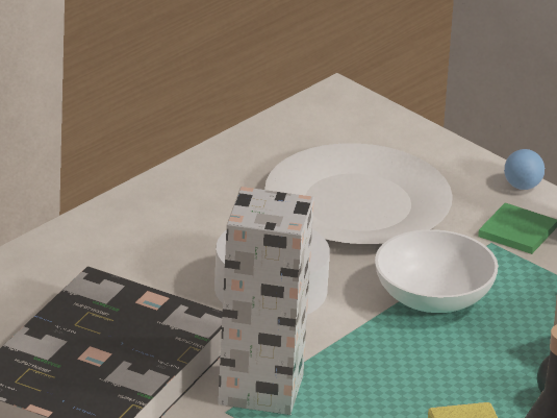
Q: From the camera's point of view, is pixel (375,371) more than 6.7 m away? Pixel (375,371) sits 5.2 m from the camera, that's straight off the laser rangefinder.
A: No.
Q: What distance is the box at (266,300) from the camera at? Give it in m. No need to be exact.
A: 5
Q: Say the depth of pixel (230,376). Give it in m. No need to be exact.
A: 5.1
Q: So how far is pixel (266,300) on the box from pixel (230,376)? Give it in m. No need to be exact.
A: 0.1
